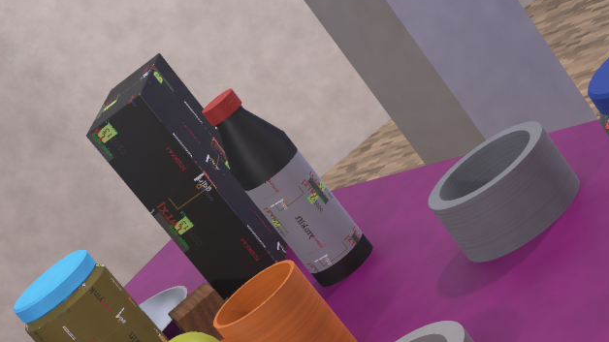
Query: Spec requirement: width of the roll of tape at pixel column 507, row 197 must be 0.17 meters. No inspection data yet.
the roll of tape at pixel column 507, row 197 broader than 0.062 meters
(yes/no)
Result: yes
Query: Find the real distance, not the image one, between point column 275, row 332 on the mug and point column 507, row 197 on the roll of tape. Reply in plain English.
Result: Measured in 3D, the distance from point column 275, row 332 on the mug to point column 507, row 197 on the roll of tape is 0.182 meters.
